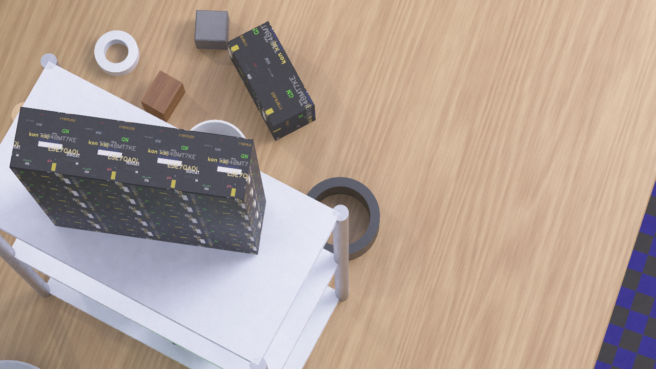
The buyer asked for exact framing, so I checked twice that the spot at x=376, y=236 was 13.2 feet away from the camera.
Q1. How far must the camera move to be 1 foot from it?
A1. 12.2 feet

